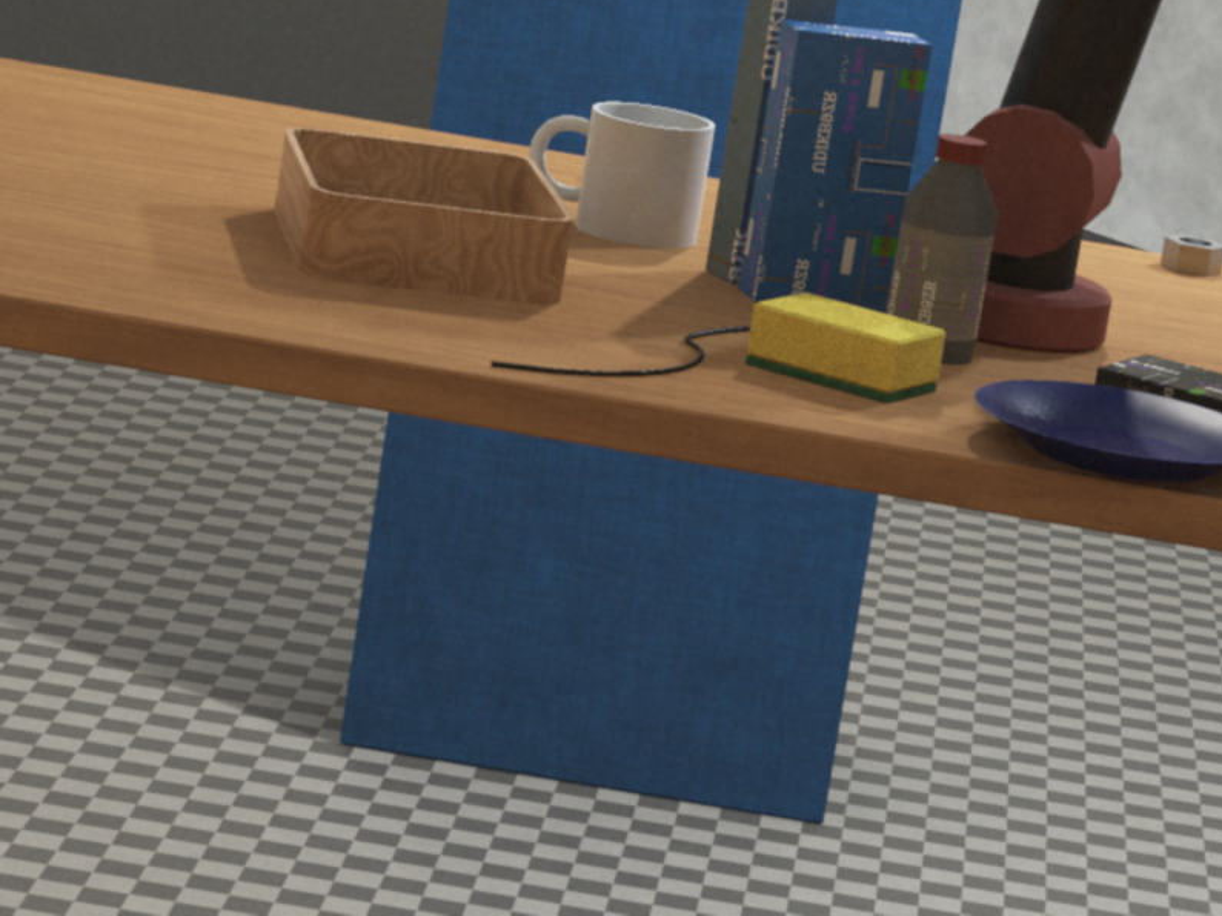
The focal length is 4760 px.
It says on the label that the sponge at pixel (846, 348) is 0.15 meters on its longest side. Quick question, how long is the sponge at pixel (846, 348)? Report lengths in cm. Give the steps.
Real span ≈ 15.0 cm (from the question)
No estimate is needed, so the answer is 15.0 cm.
